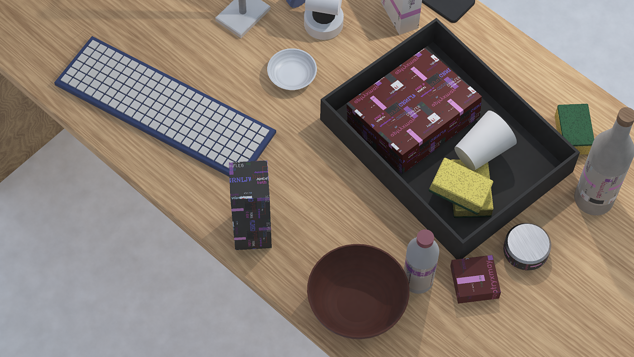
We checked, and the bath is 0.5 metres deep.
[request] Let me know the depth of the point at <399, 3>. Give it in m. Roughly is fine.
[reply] Approximately 2.7 metres.
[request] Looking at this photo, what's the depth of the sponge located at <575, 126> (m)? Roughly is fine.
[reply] 2.6 metres or so.
